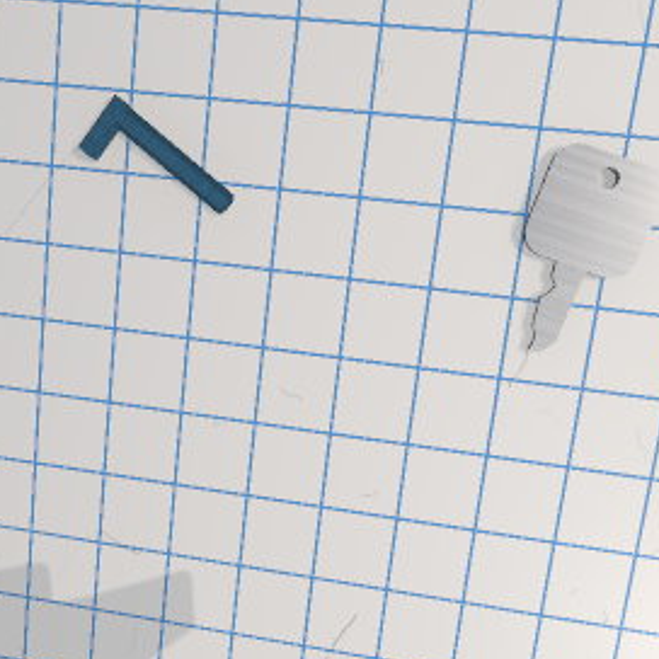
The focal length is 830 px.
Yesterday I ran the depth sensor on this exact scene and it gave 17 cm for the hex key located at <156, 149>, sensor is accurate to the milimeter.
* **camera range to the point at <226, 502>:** 18 cm
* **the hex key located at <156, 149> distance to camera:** 17 cm
